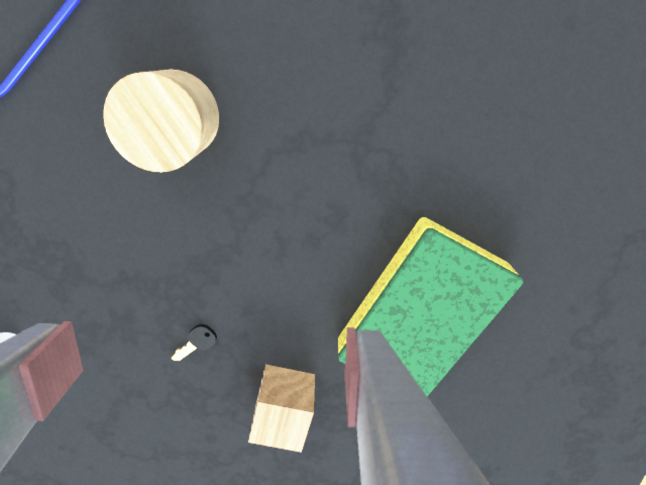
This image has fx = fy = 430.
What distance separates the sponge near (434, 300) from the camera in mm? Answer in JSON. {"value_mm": 264}
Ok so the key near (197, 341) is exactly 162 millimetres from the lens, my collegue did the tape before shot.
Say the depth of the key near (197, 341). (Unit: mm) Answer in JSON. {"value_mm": 162}
